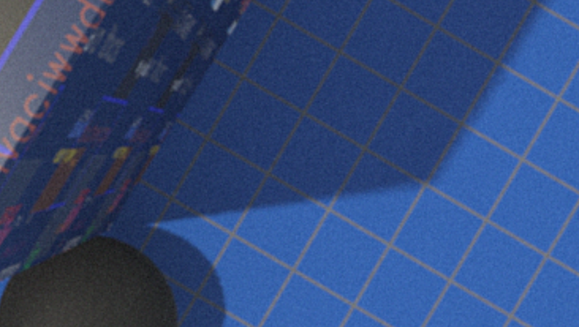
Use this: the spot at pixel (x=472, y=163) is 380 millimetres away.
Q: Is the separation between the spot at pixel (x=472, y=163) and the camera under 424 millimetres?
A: Yes
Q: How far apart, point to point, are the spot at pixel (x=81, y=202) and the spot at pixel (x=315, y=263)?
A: 109 millimetres
